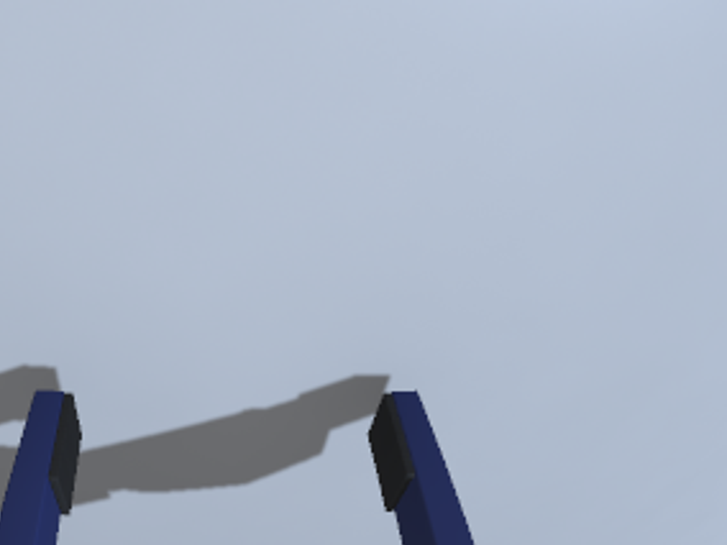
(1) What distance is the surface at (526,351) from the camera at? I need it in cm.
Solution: The surface at (526,351) sits 14.2 centimeters from the camera.
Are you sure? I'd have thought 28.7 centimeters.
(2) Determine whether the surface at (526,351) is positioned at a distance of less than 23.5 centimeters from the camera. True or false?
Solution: true
